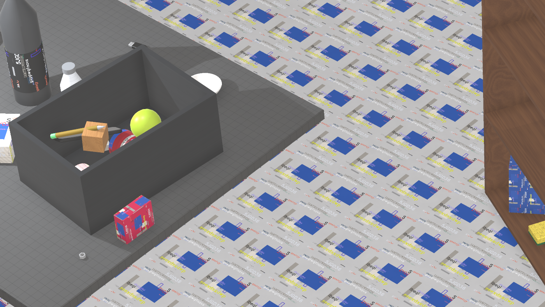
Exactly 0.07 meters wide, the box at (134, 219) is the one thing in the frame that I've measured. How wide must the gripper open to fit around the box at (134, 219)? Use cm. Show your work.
Actual size = 7.0 cm (your figure)
So the width is 7.0 cm.
